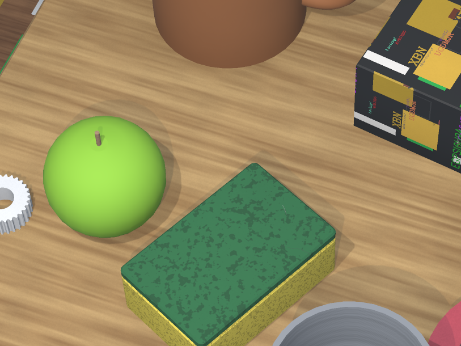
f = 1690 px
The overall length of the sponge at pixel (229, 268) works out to 10.3 centimeters.
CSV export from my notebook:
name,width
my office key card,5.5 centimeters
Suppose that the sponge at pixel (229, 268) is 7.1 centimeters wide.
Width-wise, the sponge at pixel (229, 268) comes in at 7.1 centimeters.
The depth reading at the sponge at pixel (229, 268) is 85.7 centimeters.
